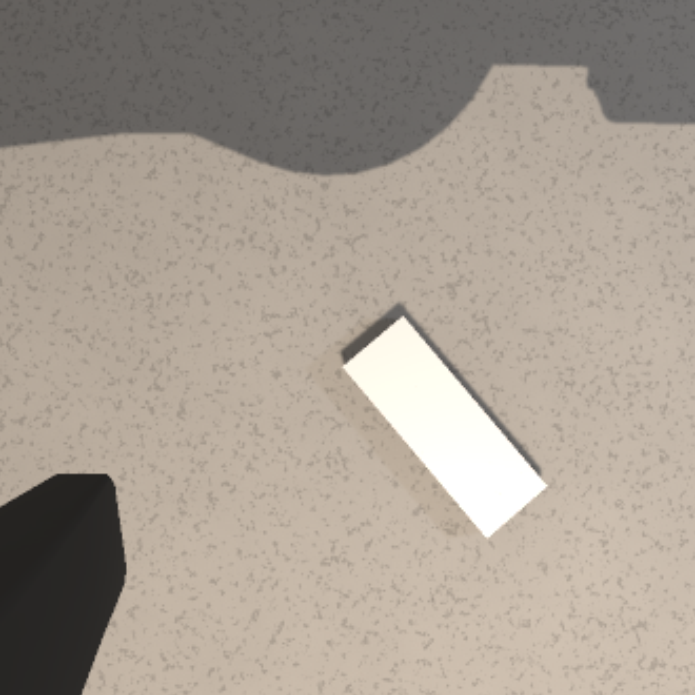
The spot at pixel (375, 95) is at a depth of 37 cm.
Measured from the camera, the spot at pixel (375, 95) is 37 cm away.
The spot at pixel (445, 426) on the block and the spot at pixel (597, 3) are 20 cm apart.
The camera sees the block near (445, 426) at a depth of 34 cm.
